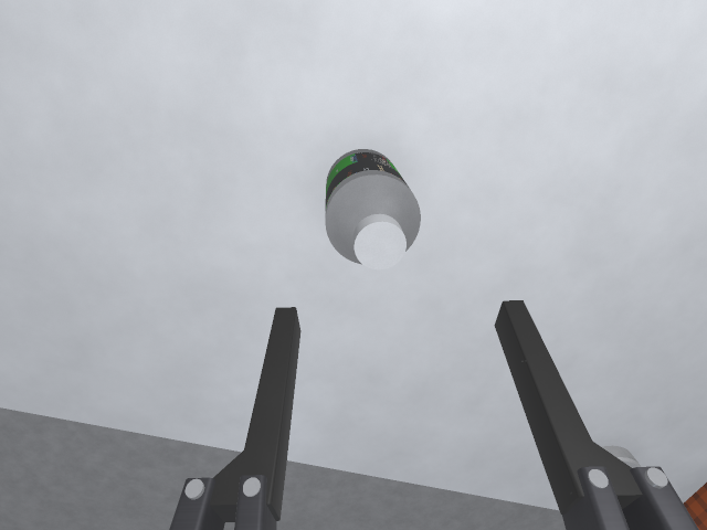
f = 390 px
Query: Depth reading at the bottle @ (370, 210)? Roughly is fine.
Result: 0.23 metres
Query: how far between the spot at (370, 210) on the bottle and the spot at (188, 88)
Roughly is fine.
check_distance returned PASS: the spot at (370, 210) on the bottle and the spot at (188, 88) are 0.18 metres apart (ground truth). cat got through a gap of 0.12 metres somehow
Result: 0.18 metres
